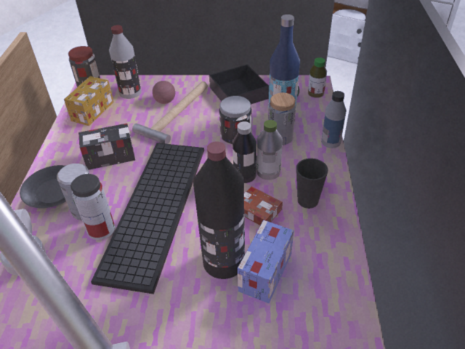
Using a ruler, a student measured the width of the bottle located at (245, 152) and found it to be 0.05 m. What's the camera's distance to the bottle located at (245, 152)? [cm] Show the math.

True size ≈ 5.0 cm, as given
Opposite edges: (233, 152), (256, 152)
Size in pixels = 256 − 233 = 23 px
Focal length ≈ 460 px
Distance from the camera = focal length × true size ÷ size in pixels = 460 × 5.0 ÷ 23 = 100.0 cm
